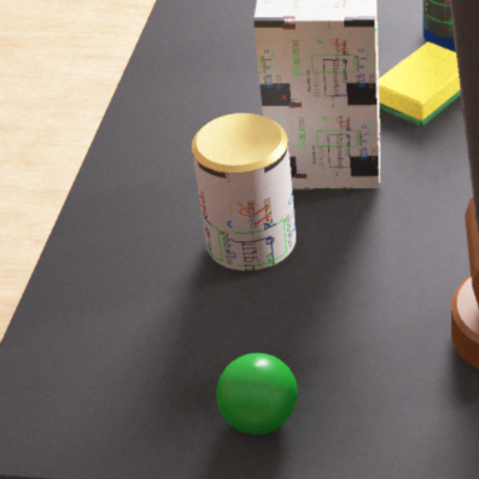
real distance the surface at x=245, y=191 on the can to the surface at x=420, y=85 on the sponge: 270 millimetres
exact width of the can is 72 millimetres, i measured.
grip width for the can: 72 millimetres
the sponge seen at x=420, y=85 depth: 1163 millimetres
